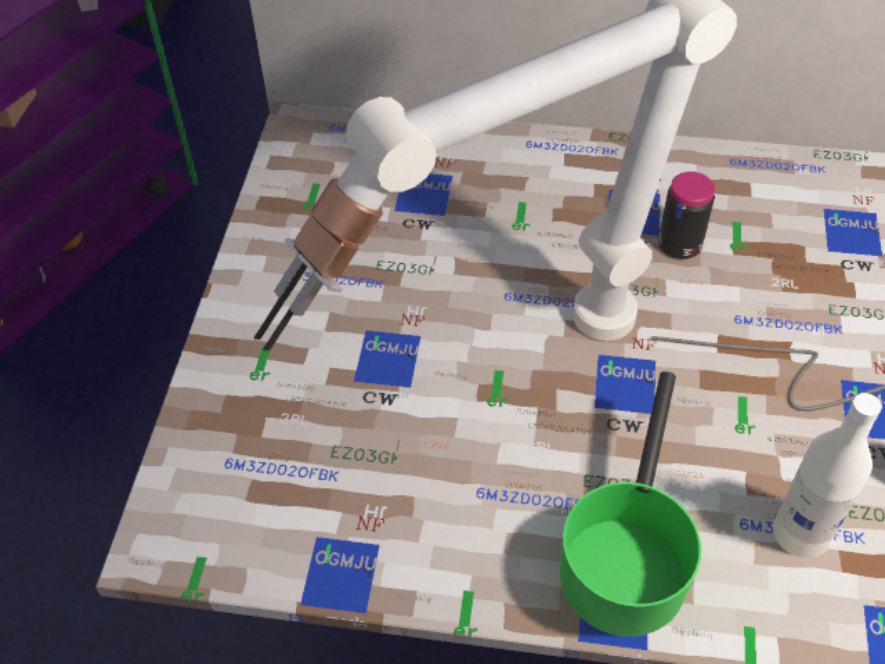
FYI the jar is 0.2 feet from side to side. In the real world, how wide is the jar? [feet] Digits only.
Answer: 0.2
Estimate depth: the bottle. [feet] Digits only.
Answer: 3.7
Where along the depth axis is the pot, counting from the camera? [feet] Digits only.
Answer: 4.1
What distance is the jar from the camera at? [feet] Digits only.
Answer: 4.8
